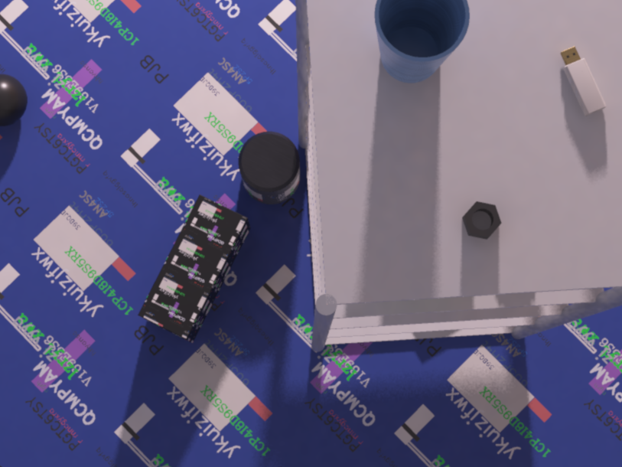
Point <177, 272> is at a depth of 164.8 cm.
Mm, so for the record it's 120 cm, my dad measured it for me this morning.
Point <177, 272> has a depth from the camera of 120 cm.
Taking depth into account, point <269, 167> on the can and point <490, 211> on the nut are 45.2 cm apart.
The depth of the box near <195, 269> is 120 cm.
